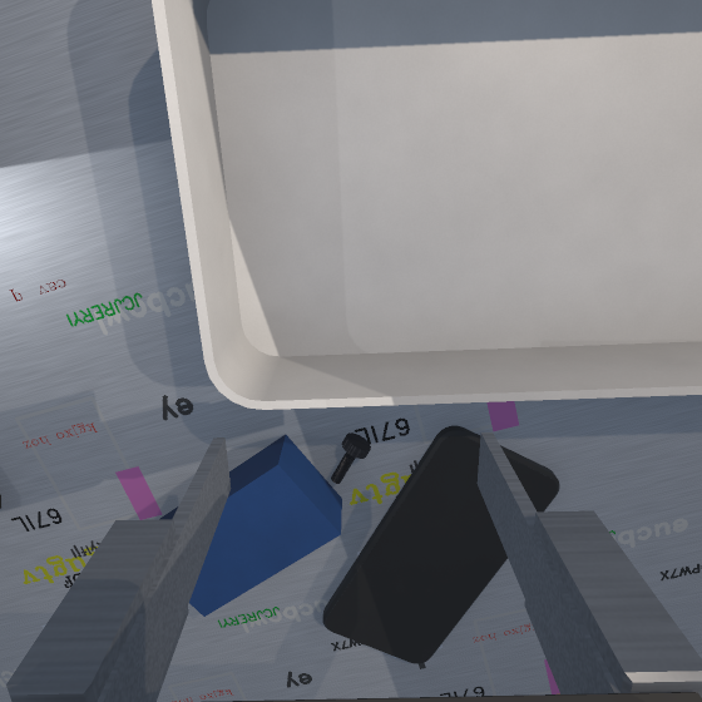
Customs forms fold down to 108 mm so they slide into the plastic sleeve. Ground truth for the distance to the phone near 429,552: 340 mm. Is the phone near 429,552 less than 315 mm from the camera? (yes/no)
No.
